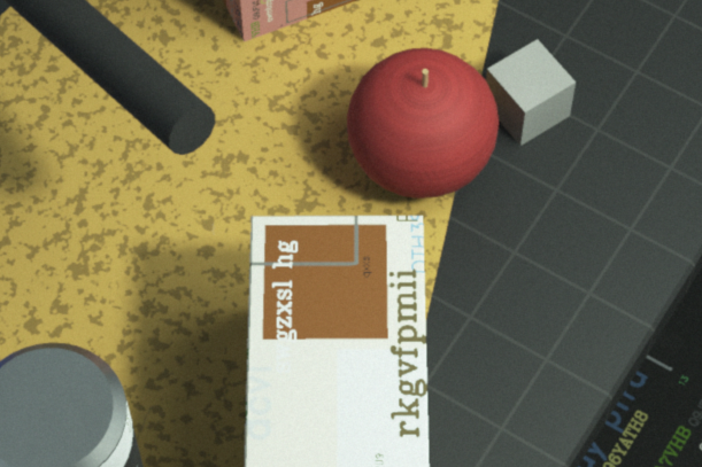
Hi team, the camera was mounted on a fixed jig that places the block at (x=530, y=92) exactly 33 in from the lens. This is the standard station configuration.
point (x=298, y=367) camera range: 28.3 in.
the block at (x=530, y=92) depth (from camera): 33 in.
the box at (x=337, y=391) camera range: 28.1 in.
